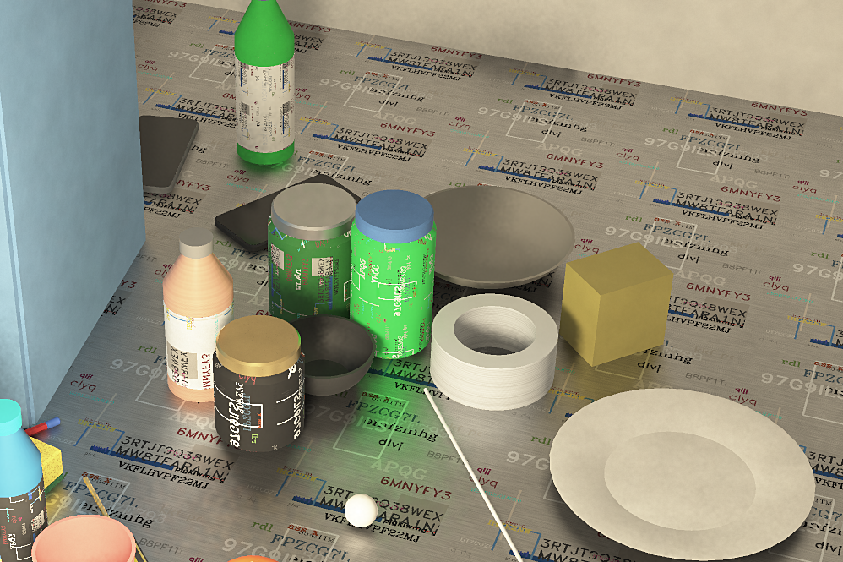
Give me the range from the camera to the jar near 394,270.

5.6 ft

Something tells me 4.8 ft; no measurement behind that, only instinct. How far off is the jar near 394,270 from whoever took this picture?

5.6 ft

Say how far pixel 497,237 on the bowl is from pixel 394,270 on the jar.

0.8 ft

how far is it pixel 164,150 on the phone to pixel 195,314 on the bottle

1.4 ft

